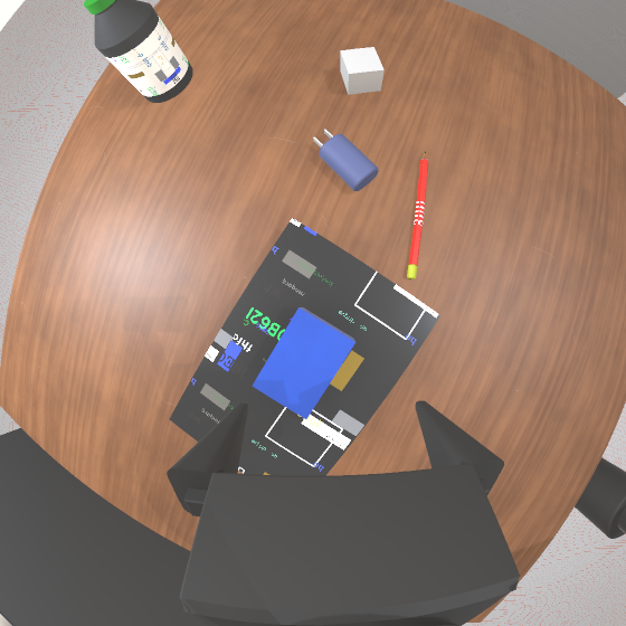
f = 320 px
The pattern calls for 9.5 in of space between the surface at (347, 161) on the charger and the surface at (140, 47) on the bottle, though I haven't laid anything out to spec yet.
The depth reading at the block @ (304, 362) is 8.4 in.
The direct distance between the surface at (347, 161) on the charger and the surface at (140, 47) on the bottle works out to 9 in.
